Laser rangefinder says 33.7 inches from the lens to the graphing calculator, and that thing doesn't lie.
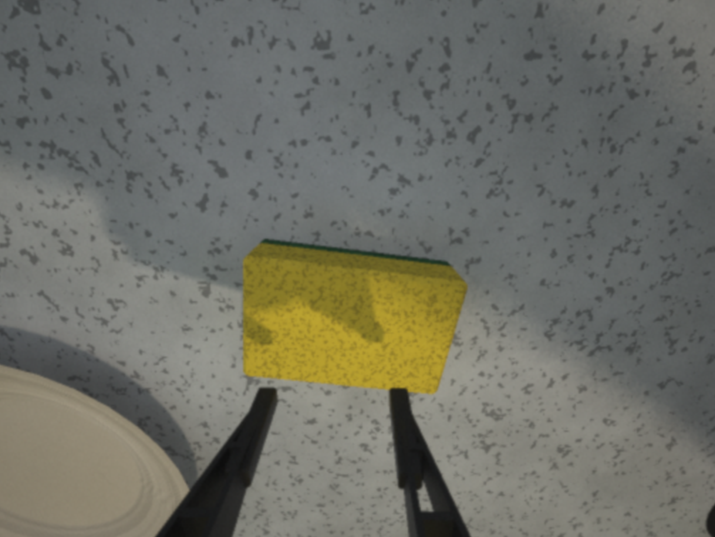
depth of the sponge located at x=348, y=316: 4.8 inches
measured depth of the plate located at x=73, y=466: 7.3 inches
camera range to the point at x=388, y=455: 7.5 inches
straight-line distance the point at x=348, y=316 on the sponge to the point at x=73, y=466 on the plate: 8.2 inches
